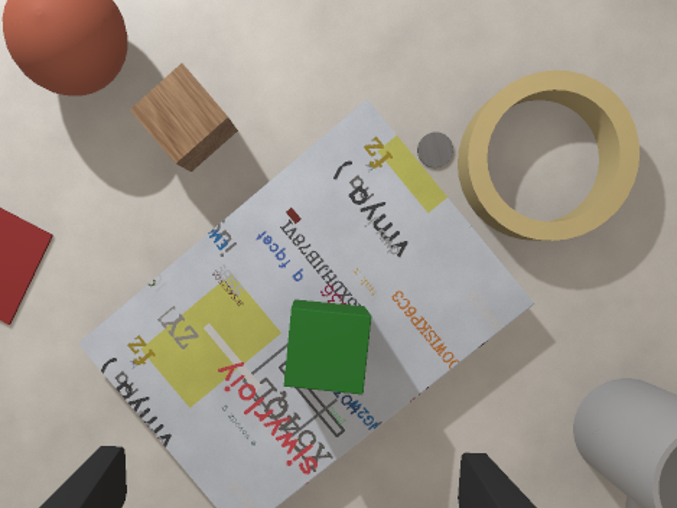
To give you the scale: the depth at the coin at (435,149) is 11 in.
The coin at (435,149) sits 11 in from the camera.
